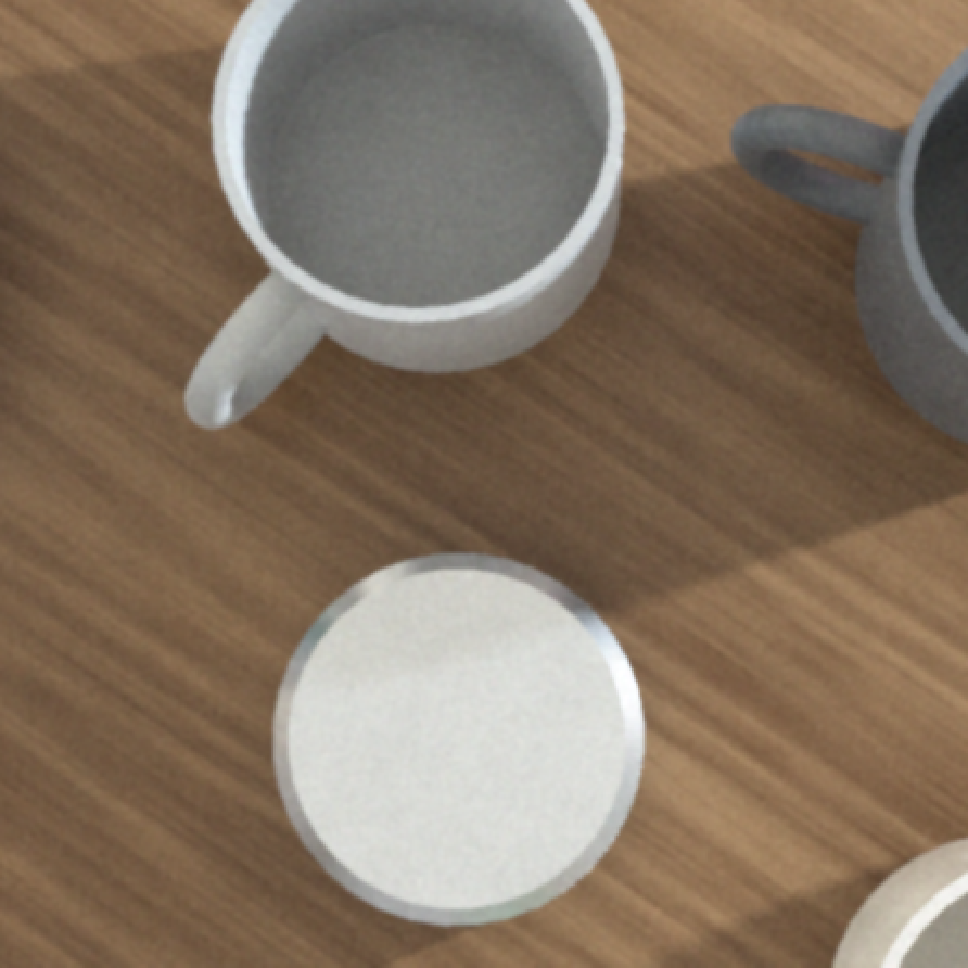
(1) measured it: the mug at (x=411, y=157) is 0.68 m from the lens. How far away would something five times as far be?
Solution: Going by the figure you gave, it's 3.4 m.
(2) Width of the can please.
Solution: 0.08 m wide.
